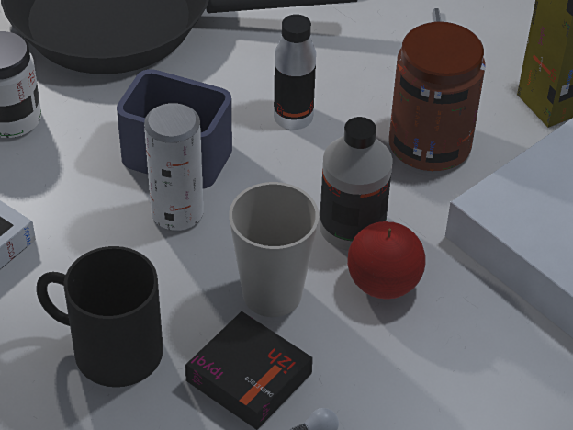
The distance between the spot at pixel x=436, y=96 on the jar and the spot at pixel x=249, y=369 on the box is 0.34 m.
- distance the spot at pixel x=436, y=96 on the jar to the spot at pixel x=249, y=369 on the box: 0.34 m
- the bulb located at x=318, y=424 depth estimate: 1.23 m
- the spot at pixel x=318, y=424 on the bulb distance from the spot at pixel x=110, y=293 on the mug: 0.24 m
